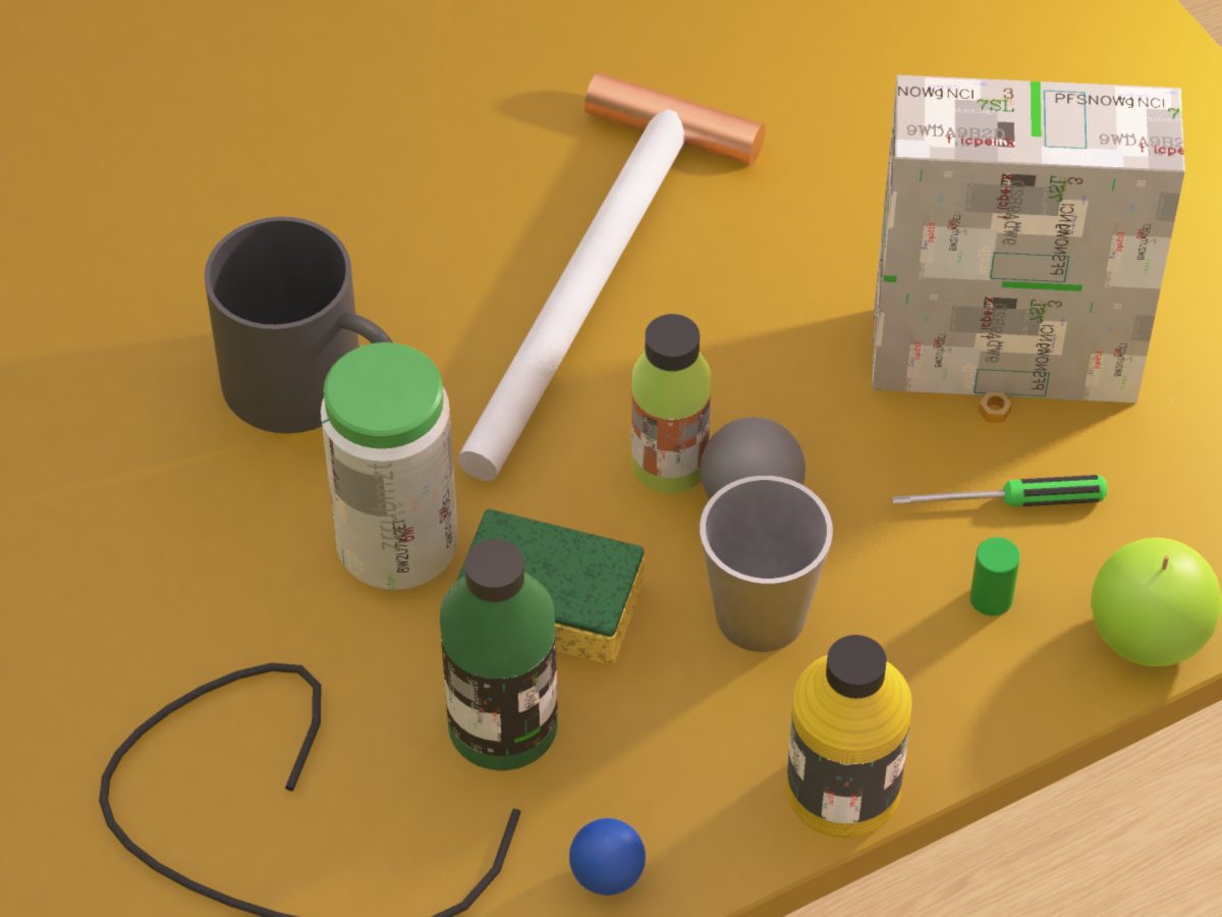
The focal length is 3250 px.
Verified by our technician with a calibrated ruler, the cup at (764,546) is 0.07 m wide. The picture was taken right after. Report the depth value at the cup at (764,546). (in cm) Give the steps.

Physical size = 7.0 cm (as stated)
Endpoints: (707, 574), (826, 551)
Apparent size = √((826 - 707)² + (574 - 551)²) = 121 px
Depth = focal length · physical size / apparent size = 3250 · 7.0 / 121 = 188.0 cm
